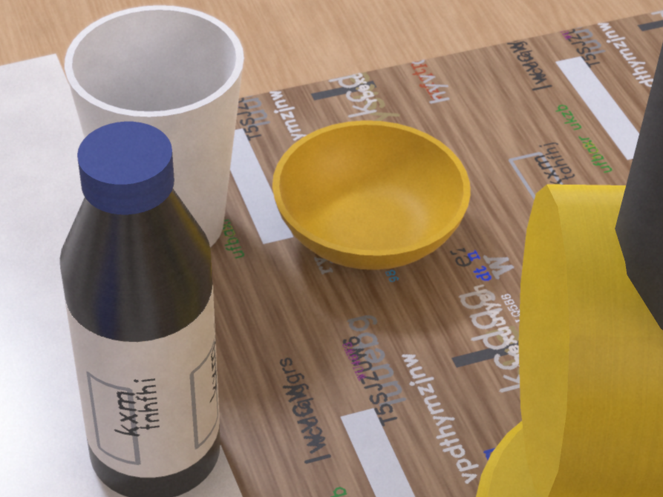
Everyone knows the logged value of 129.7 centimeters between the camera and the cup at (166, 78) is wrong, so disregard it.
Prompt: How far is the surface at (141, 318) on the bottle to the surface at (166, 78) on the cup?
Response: roughly 18.4 centimeters

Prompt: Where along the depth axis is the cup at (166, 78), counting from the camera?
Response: roughly 63.5 centimeters

